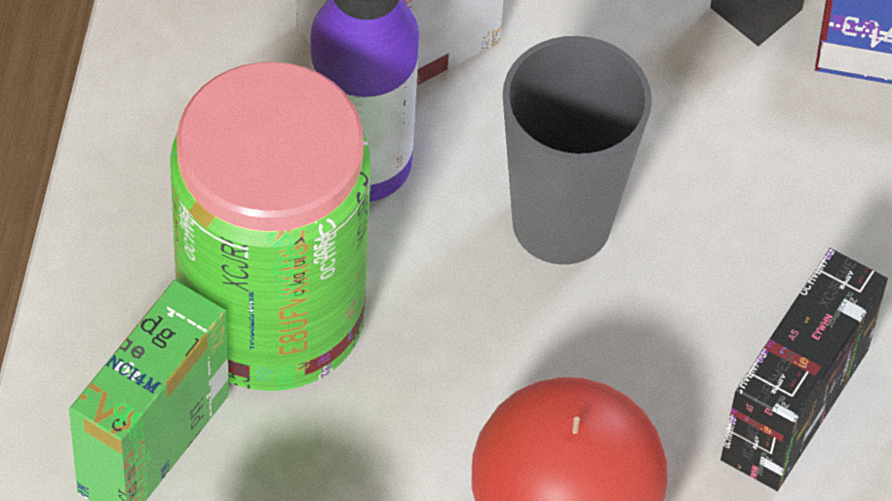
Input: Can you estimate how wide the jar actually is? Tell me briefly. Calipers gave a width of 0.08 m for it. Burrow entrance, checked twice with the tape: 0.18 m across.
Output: 0.08 m wide.
